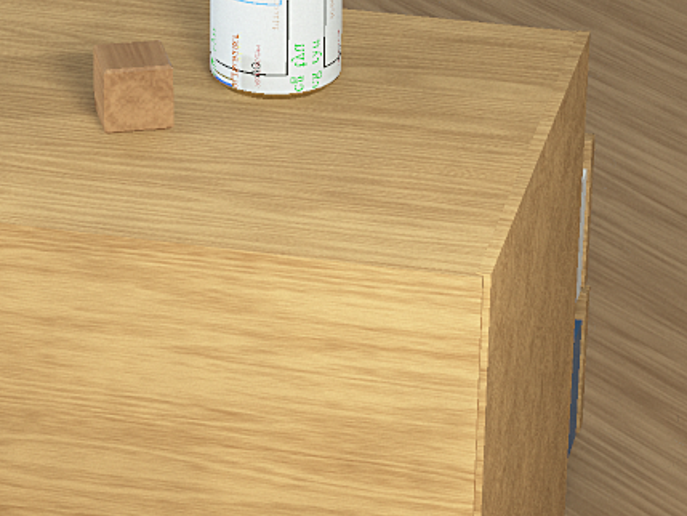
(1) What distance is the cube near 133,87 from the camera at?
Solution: 5.6 ft
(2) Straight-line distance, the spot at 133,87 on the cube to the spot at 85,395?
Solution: 0.5 ft
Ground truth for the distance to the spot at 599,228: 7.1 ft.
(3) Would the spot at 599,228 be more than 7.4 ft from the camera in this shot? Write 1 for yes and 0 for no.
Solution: 0
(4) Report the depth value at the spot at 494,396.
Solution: 5 ft
